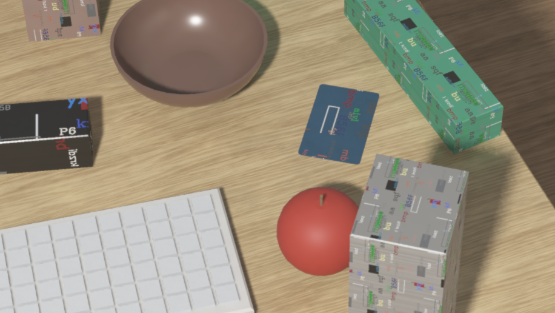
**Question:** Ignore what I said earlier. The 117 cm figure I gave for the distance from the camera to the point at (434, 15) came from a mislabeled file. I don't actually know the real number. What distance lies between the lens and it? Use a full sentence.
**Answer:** The camera sees the point at (434, 15) at a depth of 252 cm.

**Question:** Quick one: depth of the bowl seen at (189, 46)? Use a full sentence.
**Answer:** The range from the camera to the bowl seen at (189, 46) is 152.2 cm.

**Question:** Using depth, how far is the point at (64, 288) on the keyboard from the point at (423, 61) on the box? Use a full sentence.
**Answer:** As the crow flies, the point at (64, 288) on the keyboard to the point at (423, 61) on the box is 37 cm.

